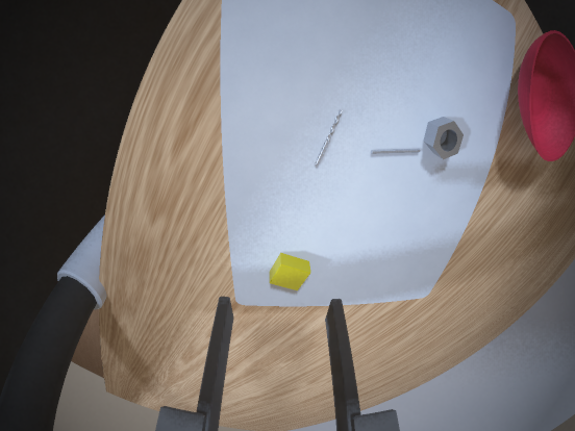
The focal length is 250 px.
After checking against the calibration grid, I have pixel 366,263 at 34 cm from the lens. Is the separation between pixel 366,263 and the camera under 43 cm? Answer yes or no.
yes
